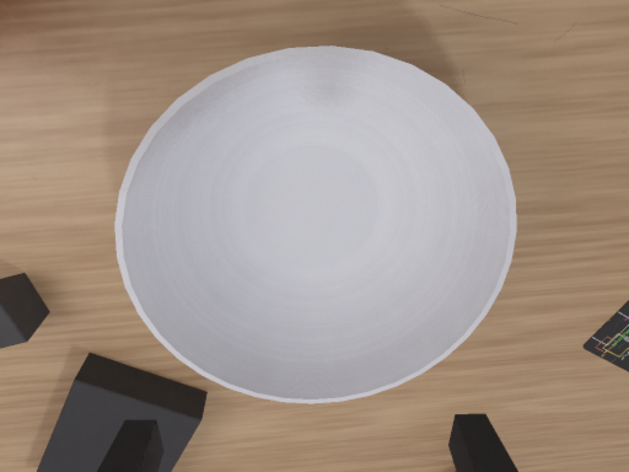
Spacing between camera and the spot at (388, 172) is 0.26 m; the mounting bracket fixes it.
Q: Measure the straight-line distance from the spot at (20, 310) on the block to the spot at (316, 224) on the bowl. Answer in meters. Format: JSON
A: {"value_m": 0.18}
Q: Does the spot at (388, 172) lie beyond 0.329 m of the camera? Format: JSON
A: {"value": false}
